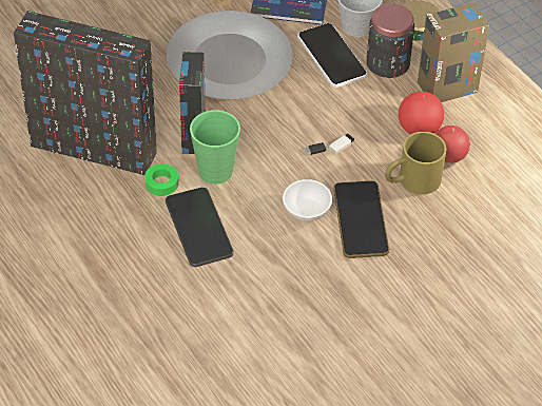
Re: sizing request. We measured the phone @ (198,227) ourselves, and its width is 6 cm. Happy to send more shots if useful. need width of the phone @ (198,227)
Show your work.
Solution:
Physical size = 6.0 cm (given)
So the width is 6.0 cm.
